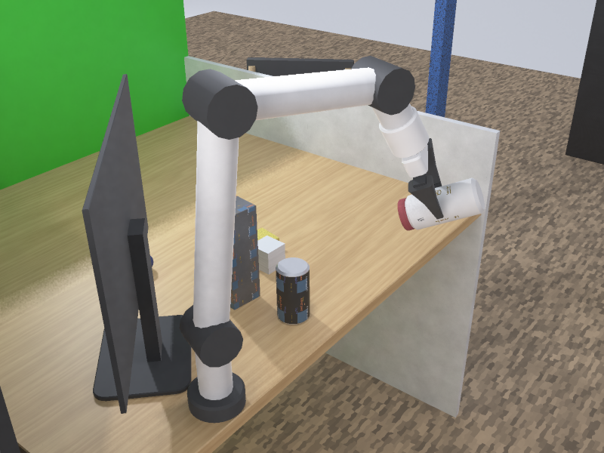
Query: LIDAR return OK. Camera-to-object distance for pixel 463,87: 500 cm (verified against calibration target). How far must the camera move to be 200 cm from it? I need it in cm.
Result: 300 cm
